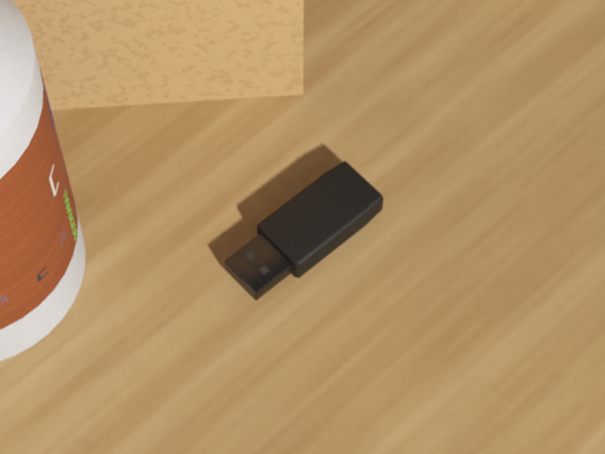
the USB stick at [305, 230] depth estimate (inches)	14.3
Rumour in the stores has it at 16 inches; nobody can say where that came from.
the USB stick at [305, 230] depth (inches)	14.3
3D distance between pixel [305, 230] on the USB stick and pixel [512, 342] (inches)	2.3
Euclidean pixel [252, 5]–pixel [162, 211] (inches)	2.3
